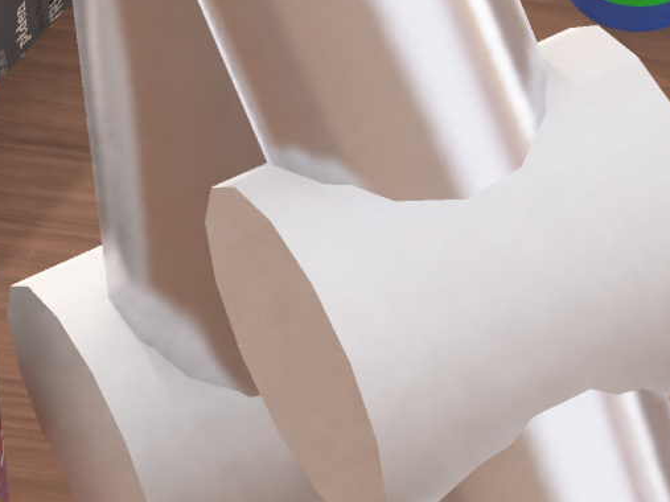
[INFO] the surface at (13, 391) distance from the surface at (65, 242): 6 centimetres
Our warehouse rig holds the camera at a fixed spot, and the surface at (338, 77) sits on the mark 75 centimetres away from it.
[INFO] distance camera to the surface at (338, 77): 75 centimetres
